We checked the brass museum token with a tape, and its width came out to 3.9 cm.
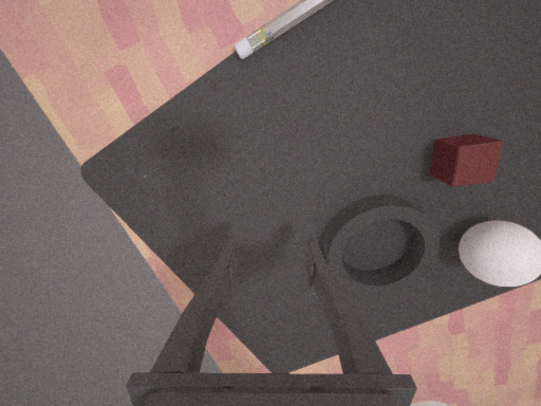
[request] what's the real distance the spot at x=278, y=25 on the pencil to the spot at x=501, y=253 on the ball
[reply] 24.7 cm.
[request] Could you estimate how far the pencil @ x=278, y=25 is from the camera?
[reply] 17.3 cm.
